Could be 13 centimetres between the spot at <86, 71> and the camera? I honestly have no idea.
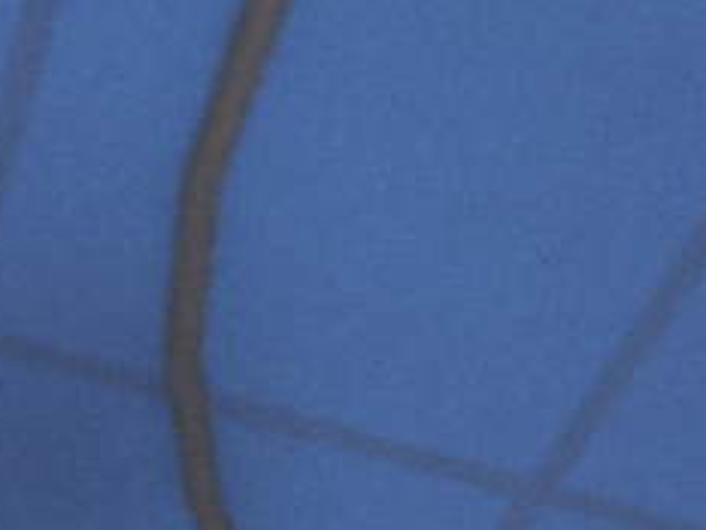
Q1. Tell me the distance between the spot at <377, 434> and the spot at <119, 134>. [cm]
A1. 3.6

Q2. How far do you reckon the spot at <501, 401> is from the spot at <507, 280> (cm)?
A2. 1.2

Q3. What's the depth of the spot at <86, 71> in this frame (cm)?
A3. 9.5

